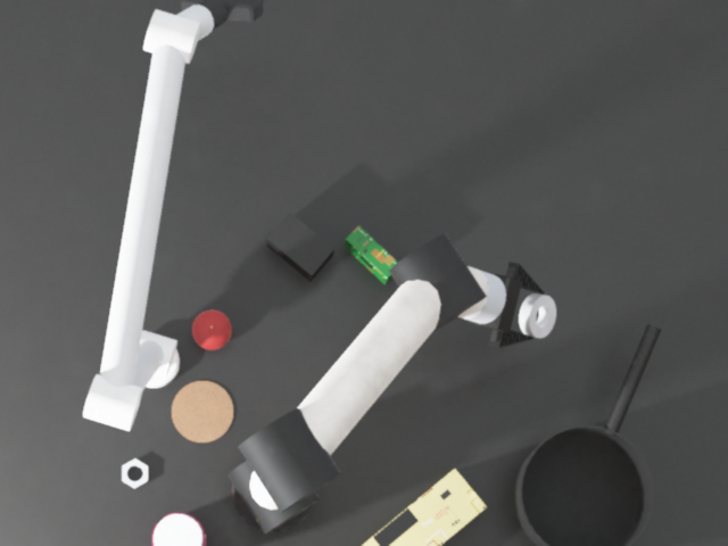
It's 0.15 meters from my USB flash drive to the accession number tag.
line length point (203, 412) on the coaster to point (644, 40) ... 0.9 meters
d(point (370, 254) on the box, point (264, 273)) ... 0.2 meters
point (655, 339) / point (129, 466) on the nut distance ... 0.8 meters
